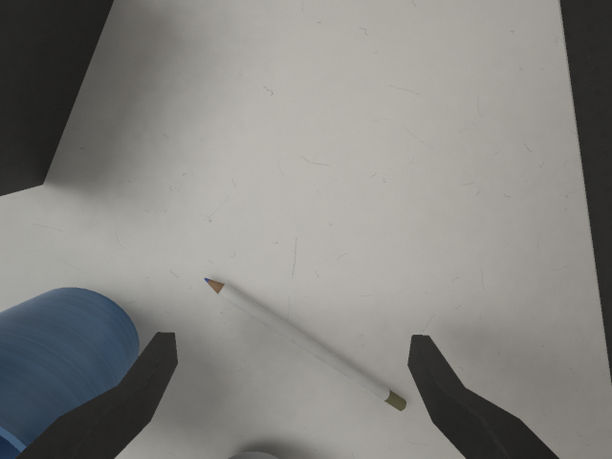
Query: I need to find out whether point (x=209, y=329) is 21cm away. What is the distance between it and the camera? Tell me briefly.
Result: 19.8cm or so.
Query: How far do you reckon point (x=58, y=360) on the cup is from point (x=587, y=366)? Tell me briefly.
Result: 26.7cm
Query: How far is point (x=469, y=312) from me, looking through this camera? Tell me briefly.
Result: I'd say 19.5cm.
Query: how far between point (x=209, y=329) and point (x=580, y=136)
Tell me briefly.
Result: roughly 120.3cm
